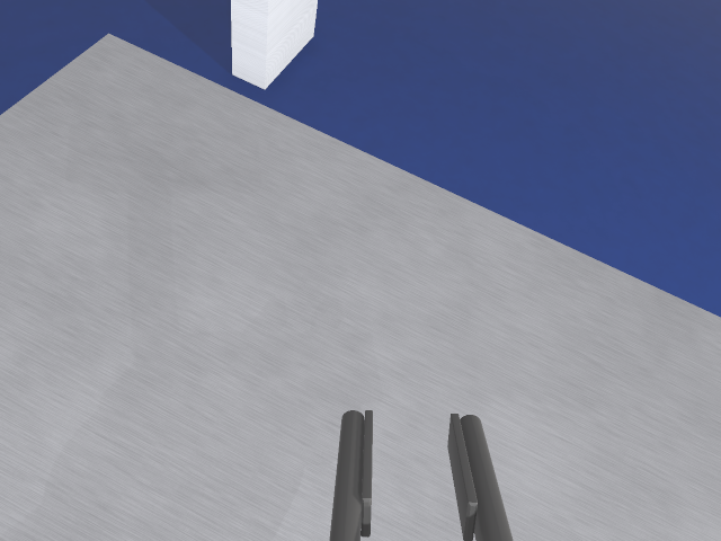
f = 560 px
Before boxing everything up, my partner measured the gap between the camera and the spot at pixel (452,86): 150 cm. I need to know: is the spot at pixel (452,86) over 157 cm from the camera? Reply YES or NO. NO.
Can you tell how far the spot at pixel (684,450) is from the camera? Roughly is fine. 24 cm from the camera.
